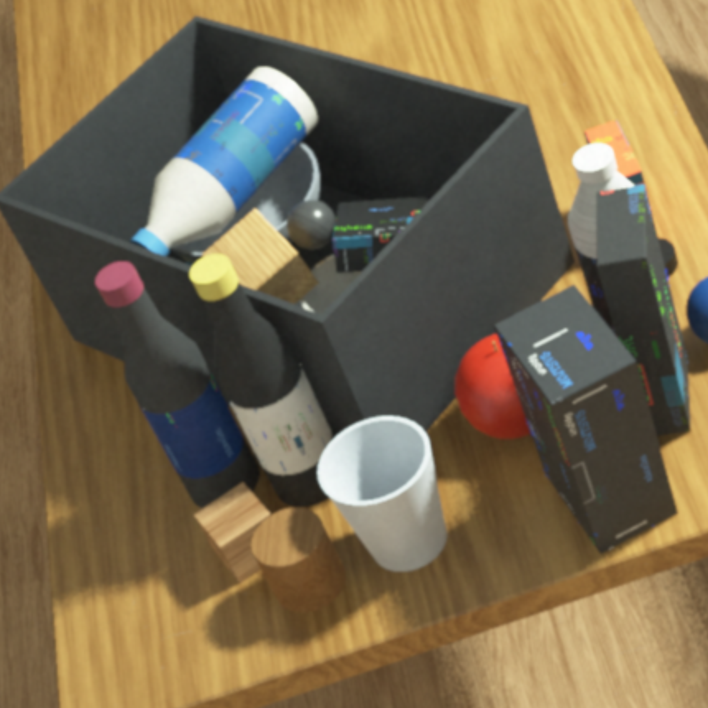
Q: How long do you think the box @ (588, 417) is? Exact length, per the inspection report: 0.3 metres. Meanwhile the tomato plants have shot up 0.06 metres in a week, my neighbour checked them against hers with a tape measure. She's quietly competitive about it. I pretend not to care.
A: 0.3 metres
